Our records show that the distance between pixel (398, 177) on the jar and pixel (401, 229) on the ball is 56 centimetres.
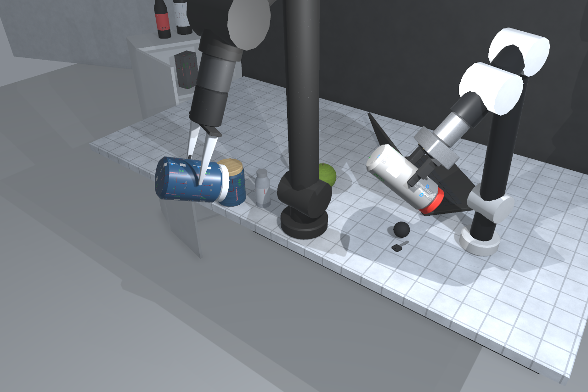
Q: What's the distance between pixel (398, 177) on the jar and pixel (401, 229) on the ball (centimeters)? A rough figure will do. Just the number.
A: 56
